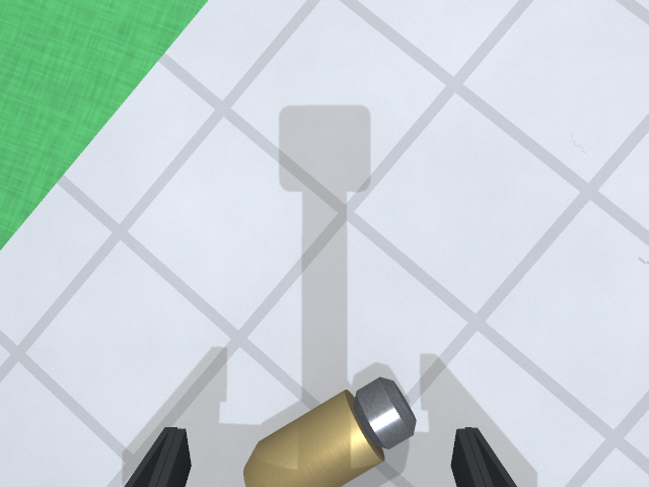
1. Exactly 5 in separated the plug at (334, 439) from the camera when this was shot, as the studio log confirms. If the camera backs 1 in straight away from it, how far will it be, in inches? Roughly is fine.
6
